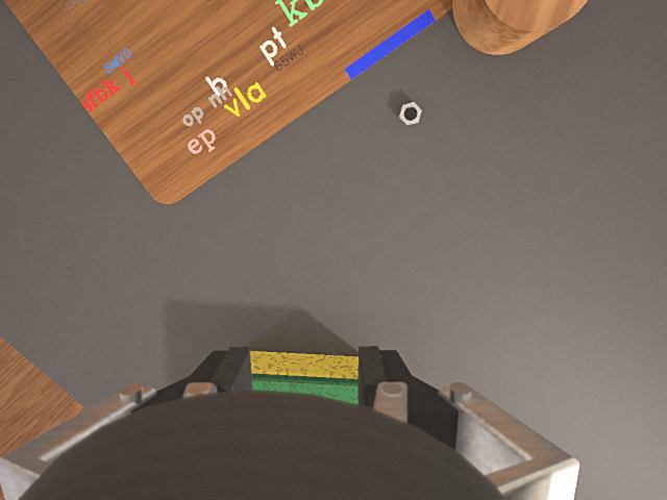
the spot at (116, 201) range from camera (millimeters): 203
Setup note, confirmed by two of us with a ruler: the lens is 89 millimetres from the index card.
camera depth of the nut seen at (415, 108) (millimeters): 186
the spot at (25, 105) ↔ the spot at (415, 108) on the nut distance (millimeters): 194
